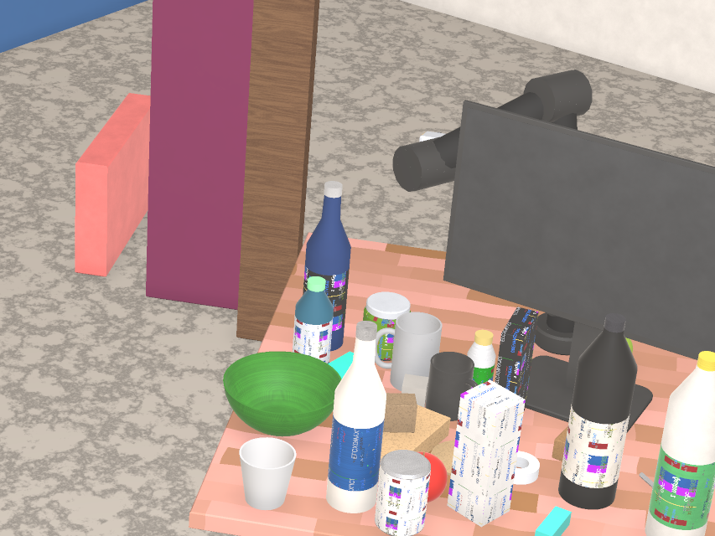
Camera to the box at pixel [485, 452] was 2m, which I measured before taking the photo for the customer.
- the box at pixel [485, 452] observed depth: 2m
